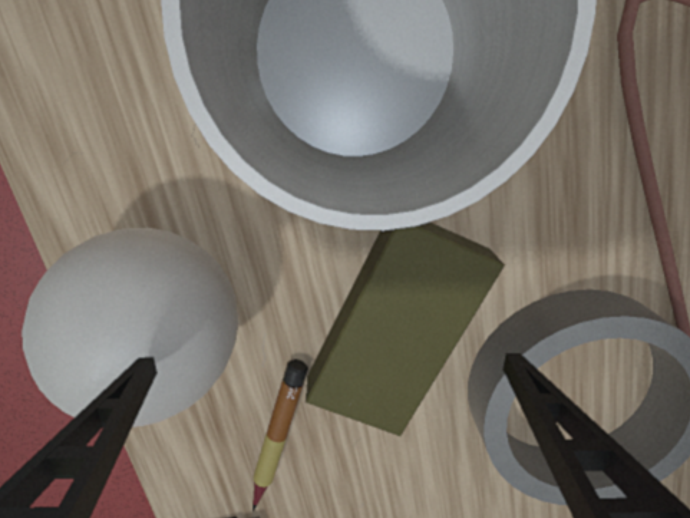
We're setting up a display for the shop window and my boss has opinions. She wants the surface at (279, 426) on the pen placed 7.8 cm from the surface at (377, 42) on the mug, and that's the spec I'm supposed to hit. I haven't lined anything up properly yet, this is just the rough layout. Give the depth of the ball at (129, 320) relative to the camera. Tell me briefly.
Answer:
About 12.4 cm.
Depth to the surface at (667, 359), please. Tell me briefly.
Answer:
Its depth is about 19.1 cm.
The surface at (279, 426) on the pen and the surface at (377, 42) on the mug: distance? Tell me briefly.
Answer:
Approximately 16.4 cm.
